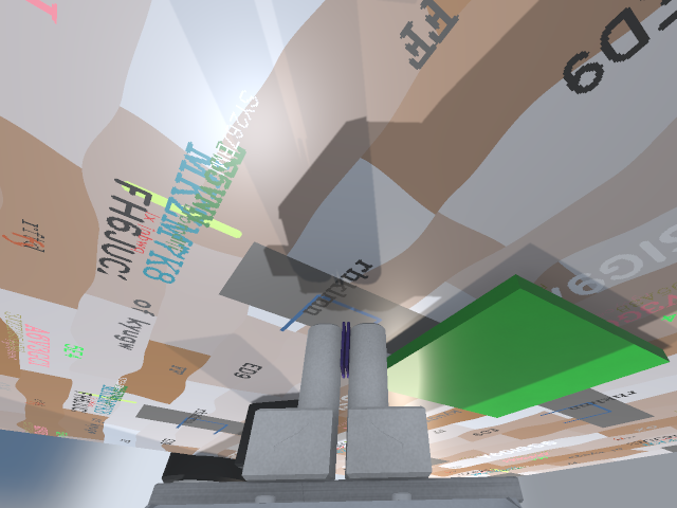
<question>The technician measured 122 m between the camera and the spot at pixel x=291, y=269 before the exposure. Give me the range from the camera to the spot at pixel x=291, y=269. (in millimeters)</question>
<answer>Roughly 122 millimetres. The 122 m figure must have the wrong number or unit.</answer>
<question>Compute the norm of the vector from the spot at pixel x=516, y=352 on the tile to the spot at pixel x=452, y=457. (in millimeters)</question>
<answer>256 millimetres</answer>
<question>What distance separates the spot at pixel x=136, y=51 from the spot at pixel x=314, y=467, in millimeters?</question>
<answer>108 millimetres</answer>
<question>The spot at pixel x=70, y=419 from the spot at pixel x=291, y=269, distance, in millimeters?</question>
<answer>277 millimetres</answer>
